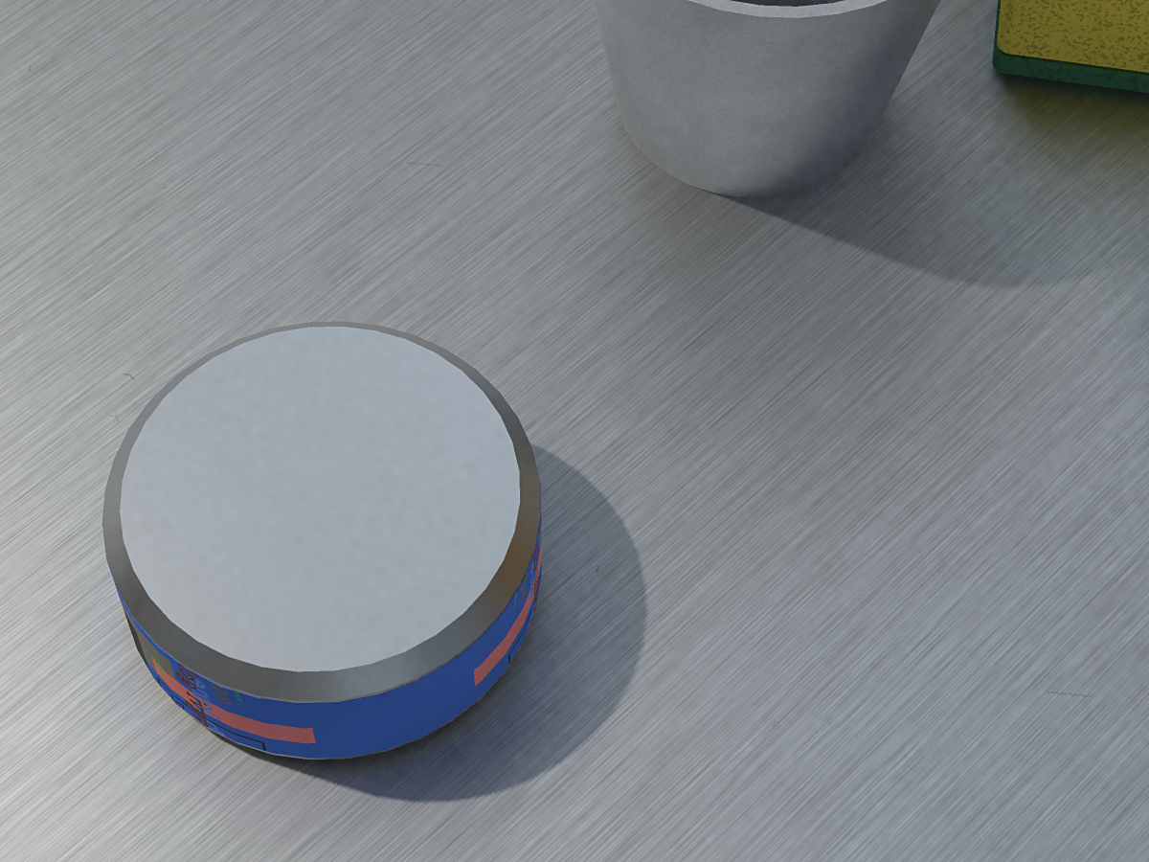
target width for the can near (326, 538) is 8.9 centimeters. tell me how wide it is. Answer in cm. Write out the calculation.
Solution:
Depth ≈ 43.3 cm
Edge pixels: (104, 540), (540, 540)
Size in the image = 540 - 104 = 436 px
Focal length ≈ 2260 px
True size = depth × size in the image / focal length = 43.3 × 436 / 2260 = 8.4 cm
